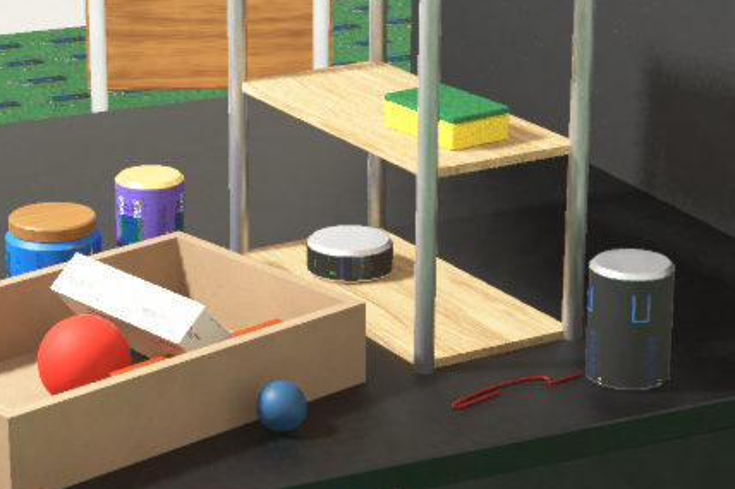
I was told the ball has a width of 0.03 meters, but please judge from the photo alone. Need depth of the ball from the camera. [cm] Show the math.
Actual size: about 4.1 cm
Edges: (264, 423), (299, 388)
Size in pixels = sqrt((299 - 264)^2 + (423 - 388)^2) = 49 px
Focal length: about 2300 px
Distance = focal length * actual size / size in pixels = 2300 * 4.1 / 49 = 192.4 cm
